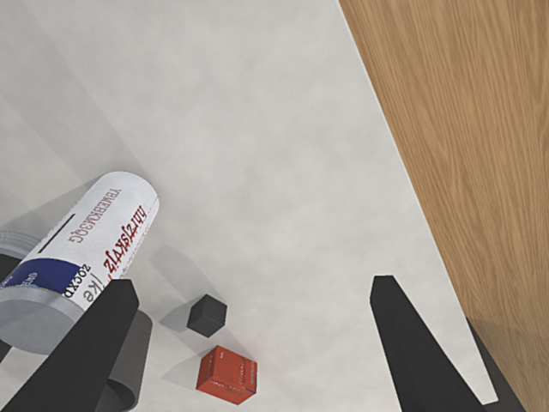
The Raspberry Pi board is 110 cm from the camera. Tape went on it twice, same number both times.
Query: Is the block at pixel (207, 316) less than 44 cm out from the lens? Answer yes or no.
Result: Yes
